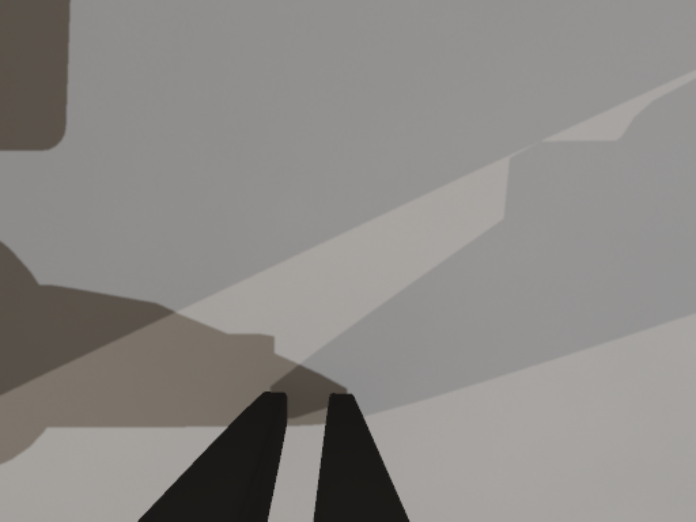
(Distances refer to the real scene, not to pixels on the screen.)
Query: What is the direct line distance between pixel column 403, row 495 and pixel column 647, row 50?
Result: I get 121 mm.
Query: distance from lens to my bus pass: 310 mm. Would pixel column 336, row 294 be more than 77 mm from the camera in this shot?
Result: yes
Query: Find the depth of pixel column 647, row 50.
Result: I'd say 90 mm.
